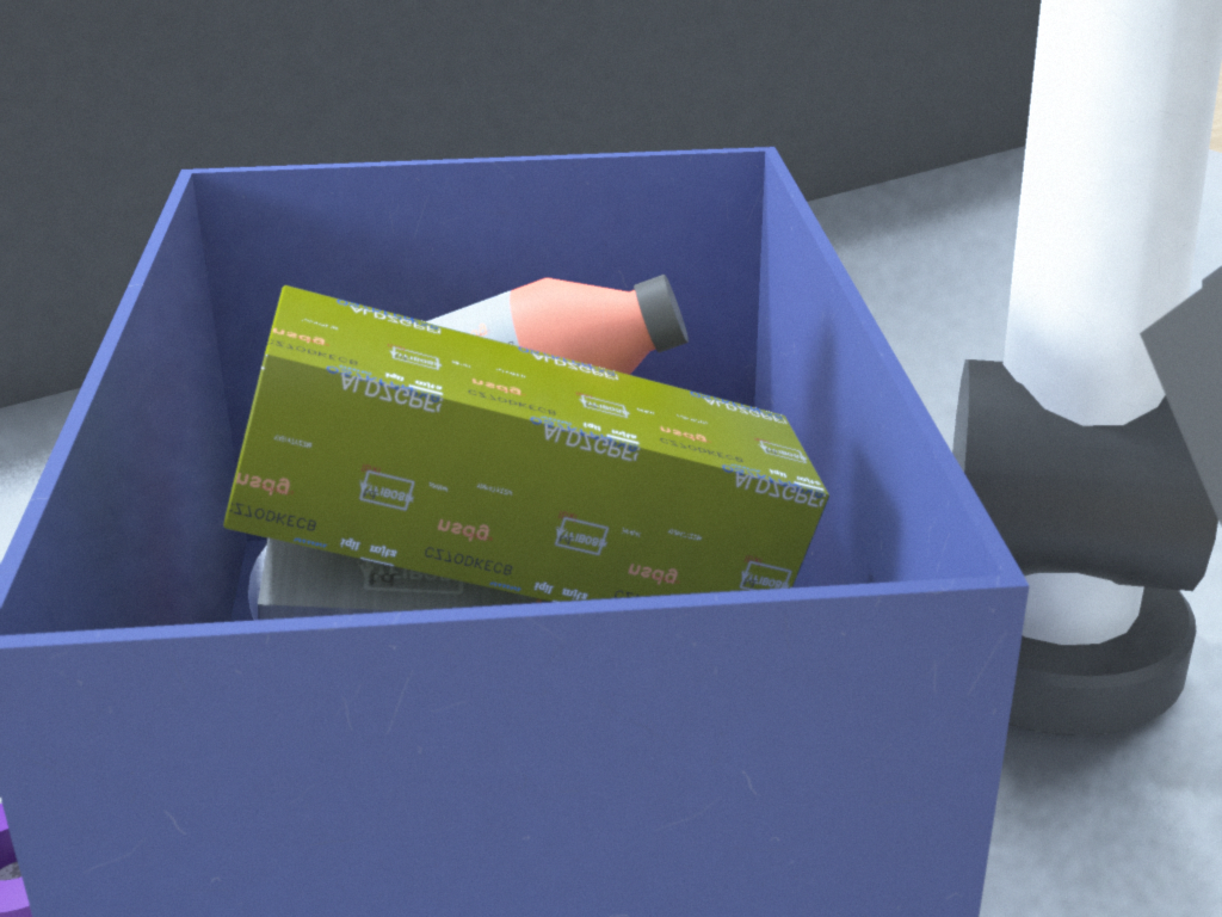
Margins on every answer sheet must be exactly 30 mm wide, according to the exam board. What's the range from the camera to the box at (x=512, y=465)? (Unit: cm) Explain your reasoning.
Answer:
True size ≈ 20.2 cm
Endpoints: (252, 406), (810, 545)
Apparent size = √((810 − 252)² + (545 − 406)²) = 575 px
Focal length ≈ 1530 px
Depth = focal length × true size ÷ apparent size = 1530 × 20.2 ÷ 575 = 53.7 cm
